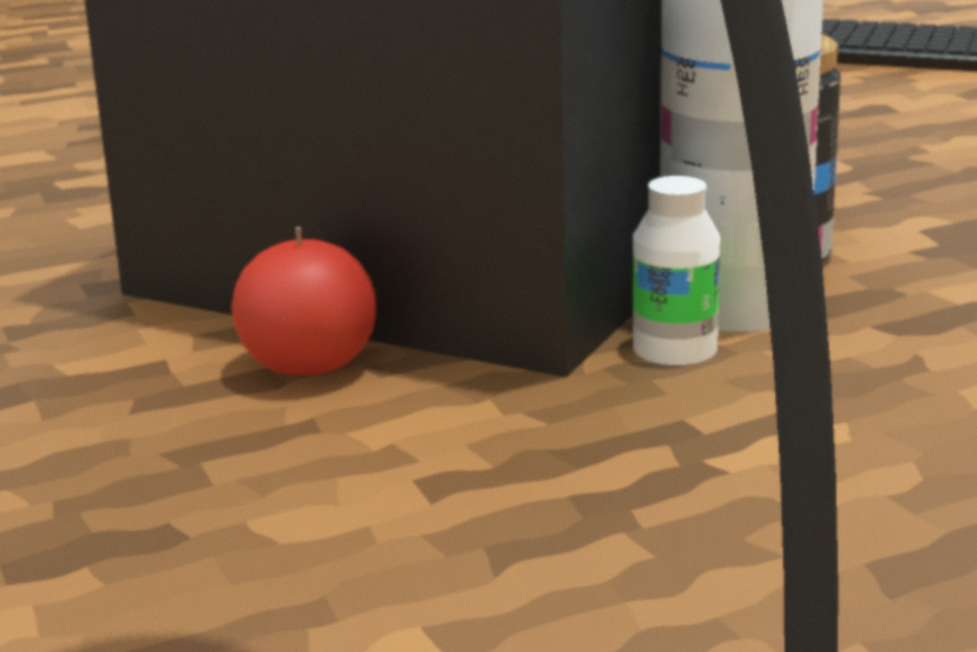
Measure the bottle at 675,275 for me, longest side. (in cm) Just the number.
10.1
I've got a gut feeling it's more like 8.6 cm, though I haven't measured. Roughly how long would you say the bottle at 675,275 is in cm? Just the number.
10.1
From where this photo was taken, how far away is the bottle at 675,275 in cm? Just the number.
81.4
